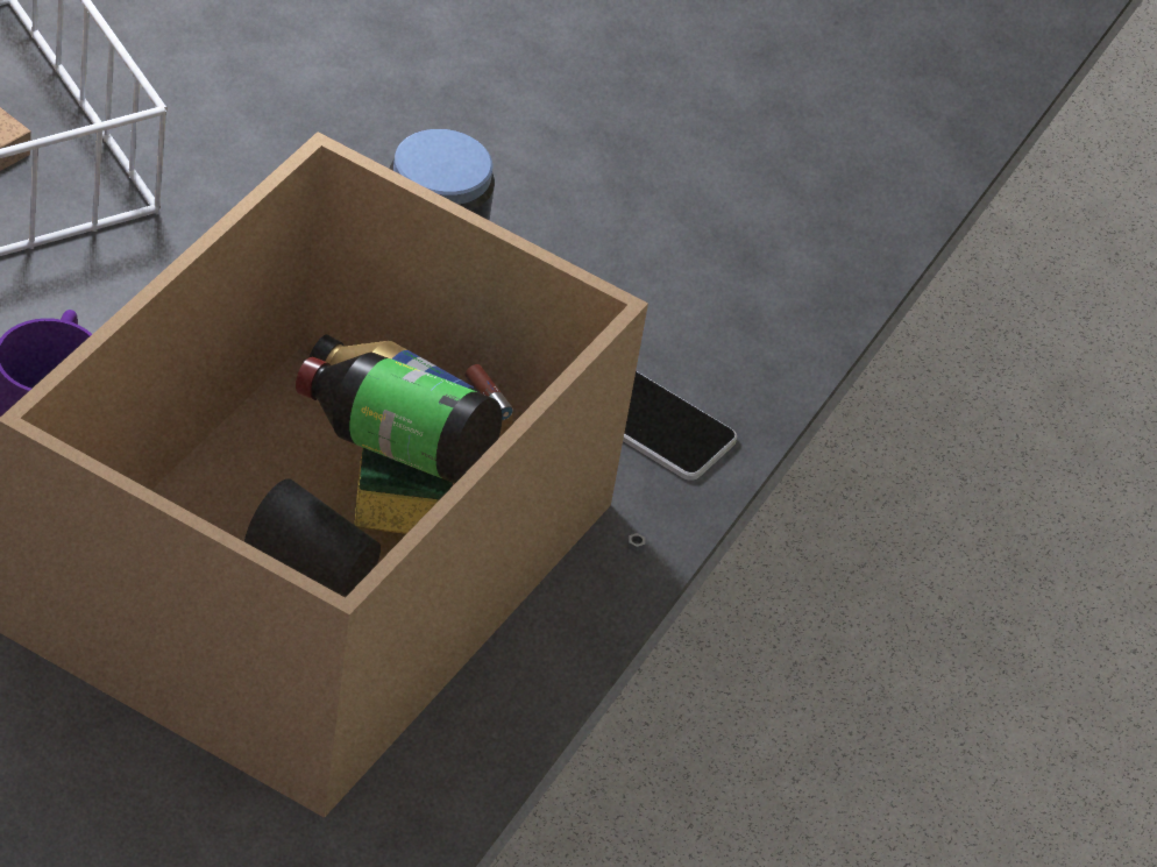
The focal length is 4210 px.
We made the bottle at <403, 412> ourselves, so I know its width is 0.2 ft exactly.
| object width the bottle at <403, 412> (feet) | 0.2 |
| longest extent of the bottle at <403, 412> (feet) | 0.5 |
